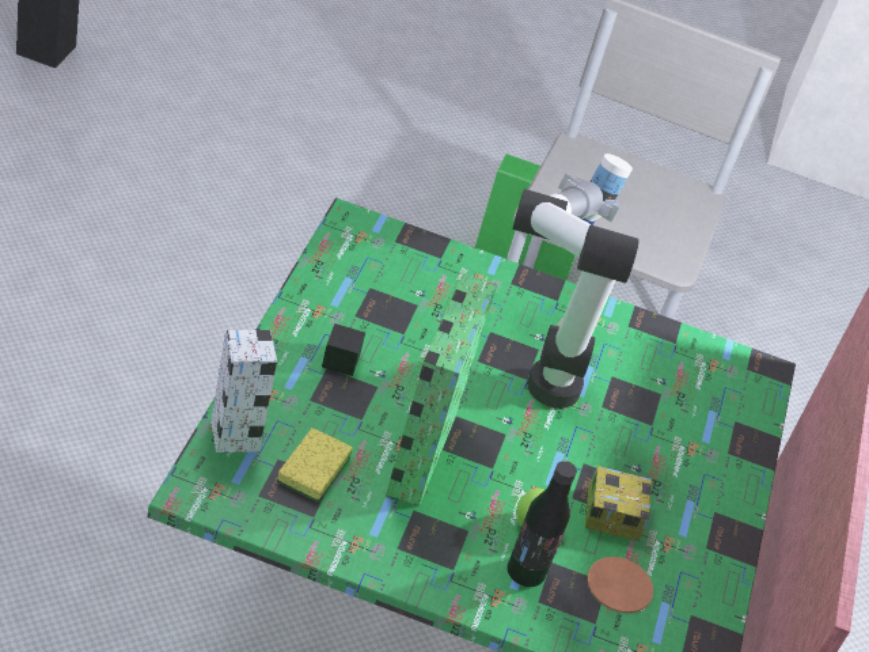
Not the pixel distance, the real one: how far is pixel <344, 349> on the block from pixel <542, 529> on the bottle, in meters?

roughly 0.49 m

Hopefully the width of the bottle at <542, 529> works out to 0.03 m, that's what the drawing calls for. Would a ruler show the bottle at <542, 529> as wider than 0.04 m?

yes

